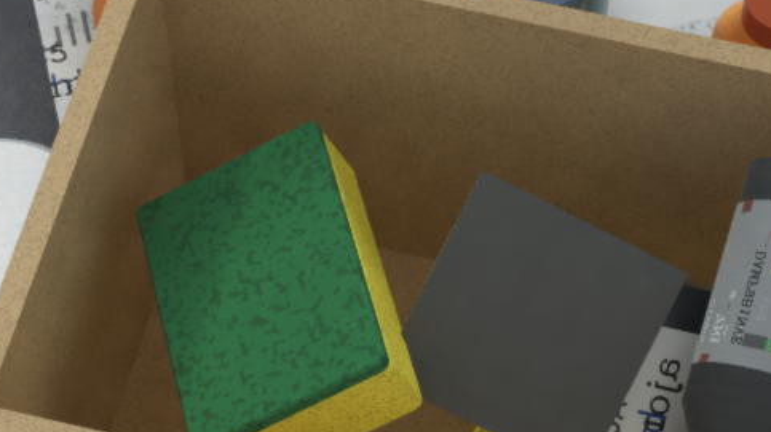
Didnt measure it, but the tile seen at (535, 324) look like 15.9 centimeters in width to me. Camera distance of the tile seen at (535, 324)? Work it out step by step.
True size ≈ 7.5 cm
Edges: (429, 273), (635, 376)
Size in pixels = √((635 − 429)² + (376 − 273)²) = 230 px
Focal length ≈ 2790 px
Distance = focal length × true size ÷ size in pixels = 2790 × 7.5 ÷ 230 = 91.0 cm
